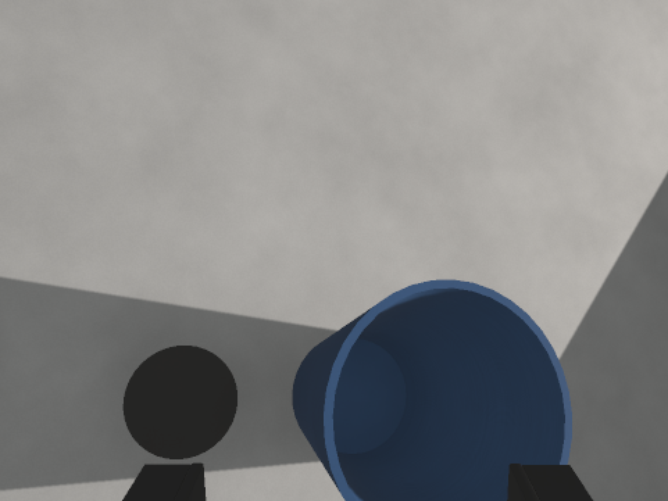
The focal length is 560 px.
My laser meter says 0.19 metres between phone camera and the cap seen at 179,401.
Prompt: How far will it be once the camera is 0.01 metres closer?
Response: 0.18 metres.

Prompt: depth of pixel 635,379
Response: 0.27 metres.

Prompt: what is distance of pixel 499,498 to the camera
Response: 0.16 metres.

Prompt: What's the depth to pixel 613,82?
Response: 0.3 metres.

